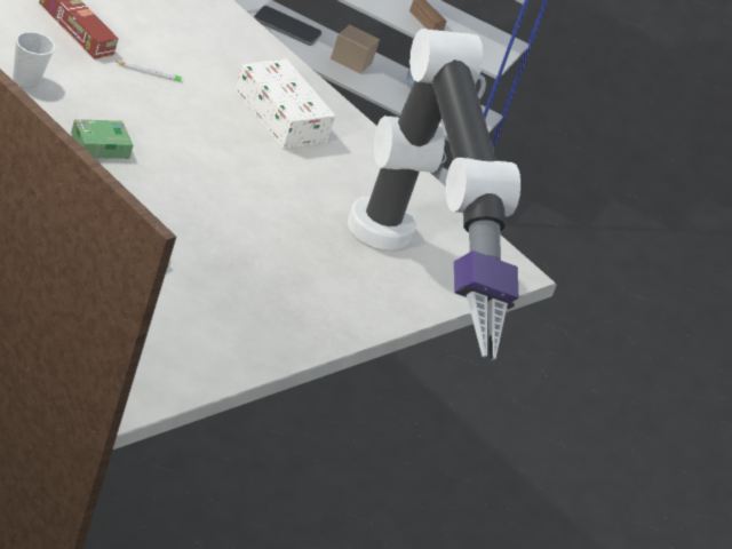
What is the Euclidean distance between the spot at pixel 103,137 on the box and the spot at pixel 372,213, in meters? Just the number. 0.47
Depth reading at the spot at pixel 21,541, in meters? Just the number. 4.86
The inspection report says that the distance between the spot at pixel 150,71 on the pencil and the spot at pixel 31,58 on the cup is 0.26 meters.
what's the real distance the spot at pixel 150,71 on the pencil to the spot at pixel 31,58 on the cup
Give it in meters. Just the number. 0.26
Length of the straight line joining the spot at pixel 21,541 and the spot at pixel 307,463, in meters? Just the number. 1.06
